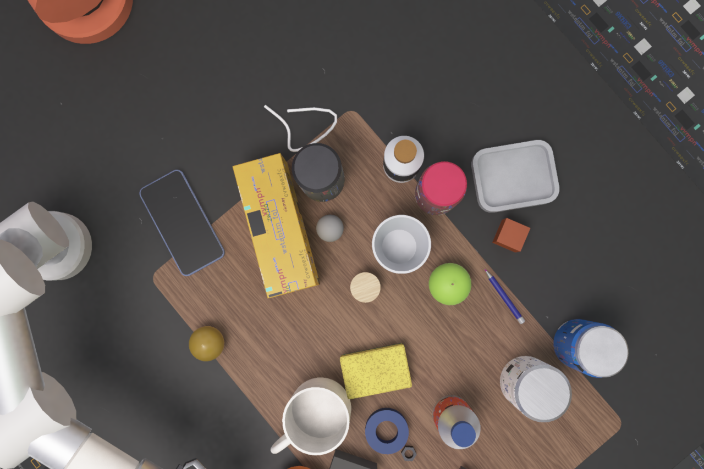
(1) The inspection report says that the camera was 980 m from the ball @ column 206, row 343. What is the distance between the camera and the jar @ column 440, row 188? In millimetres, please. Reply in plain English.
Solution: About 911 millimeters.
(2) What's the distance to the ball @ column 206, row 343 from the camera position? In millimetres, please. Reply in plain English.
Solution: Roughly 975 millimeters. The 980 m figure must have the wrong number or unit.
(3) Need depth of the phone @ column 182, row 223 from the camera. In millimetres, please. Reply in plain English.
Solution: Close to 1027 millimeters.
